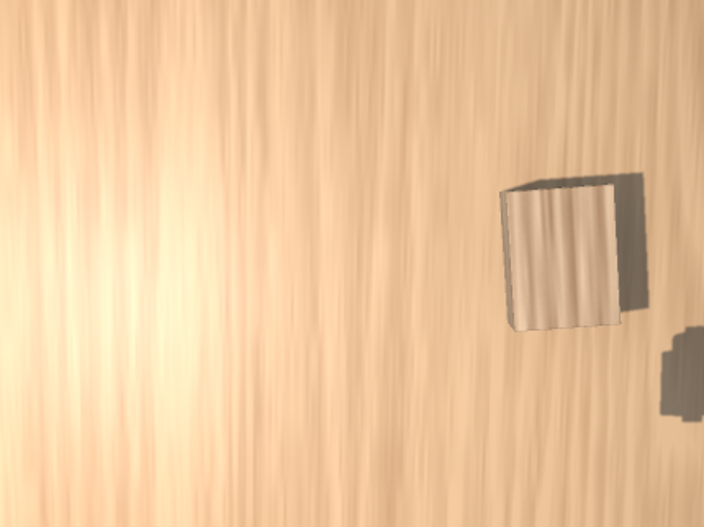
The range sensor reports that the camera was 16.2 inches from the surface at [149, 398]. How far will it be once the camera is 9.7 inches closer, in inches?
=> 6.5 inches.
